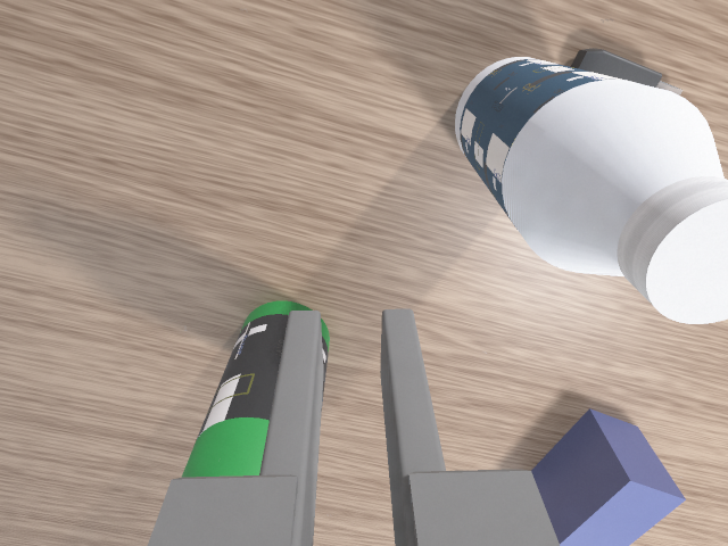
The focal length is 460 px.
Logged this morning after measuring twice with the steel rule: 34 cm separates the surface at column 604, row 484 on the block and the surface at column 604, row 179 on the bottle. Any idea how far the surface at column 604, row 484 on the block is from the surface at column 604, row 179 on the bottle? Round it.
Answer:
It comes to 34 cm.
